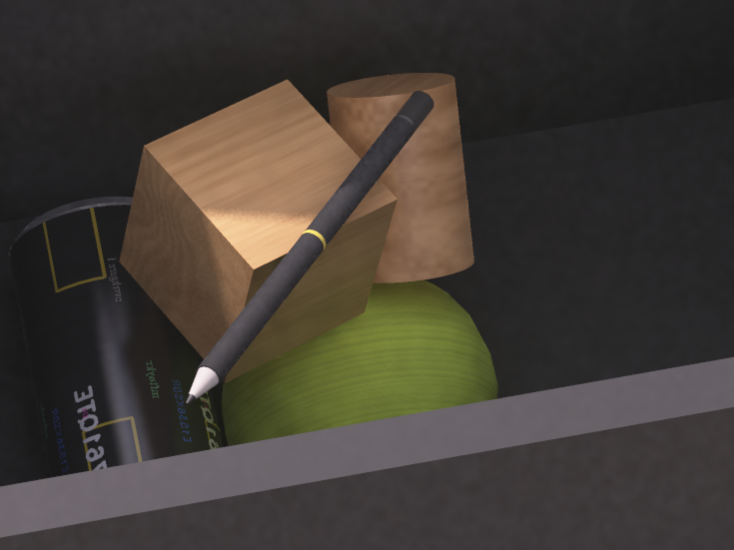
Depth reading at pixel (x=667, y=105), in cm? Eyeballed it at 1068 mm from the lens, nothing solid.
130.3
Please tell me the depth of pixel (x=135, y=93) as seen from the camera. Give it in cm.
122
